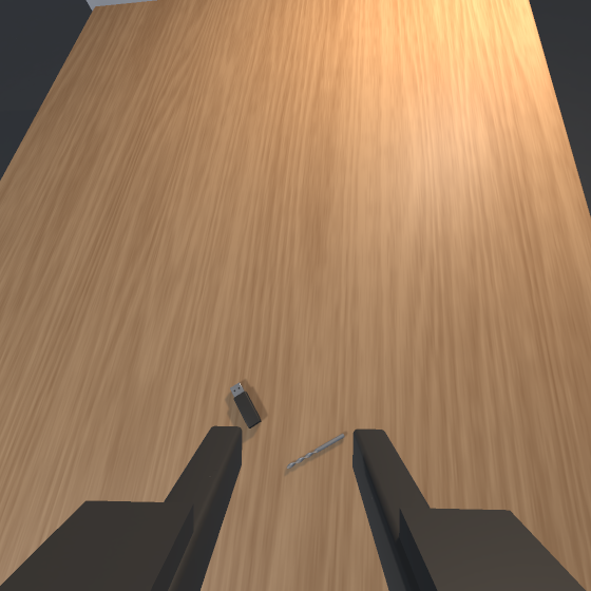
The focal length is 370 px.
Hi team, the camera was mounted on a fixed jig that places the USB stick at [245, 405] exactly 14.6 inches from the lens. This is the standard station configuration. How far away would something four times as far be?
58.4 inches

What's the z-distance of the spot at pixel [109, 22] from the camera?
28.8 inches

